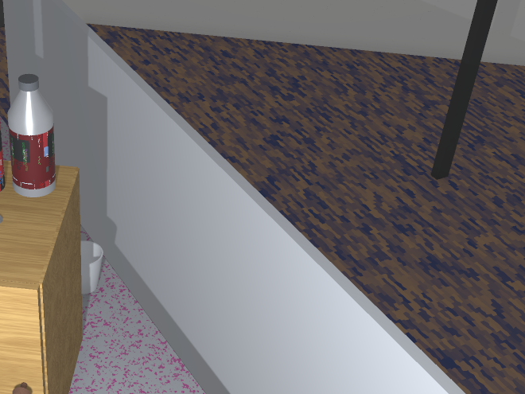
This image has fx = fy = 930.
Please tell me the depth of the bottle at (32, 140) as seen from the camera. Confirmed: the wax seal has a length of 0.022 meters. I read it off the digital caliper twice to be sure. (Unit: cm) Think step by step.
Real size ≈ 19.3 cm
Edges: (28, 74), (34, 196)
Size in the image = √((34 − 28)² + (196 − 74)²) = 122 px
Distance = focal length × real size / size in the image = 930 × 19.3 / 122 = 147.1 cm
